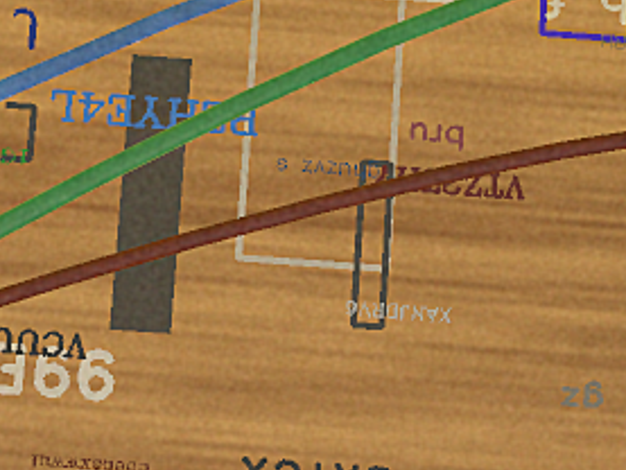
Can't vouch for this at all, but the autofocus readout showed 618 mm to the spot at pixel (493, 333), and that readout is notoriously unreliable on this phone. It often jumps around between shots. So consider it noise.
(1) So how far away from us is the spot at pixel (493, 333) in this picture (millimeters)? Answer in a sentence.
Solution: The z-distance from the camera to the spot at pixel (493, 333) is 861 mm.
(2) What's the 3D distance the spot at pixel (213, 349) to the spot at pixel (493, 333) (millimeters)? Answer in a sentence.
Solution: The 3D distance between the spot at pixel (213, 349) and the spot at pixel (493, 333) comes to 74 mm.
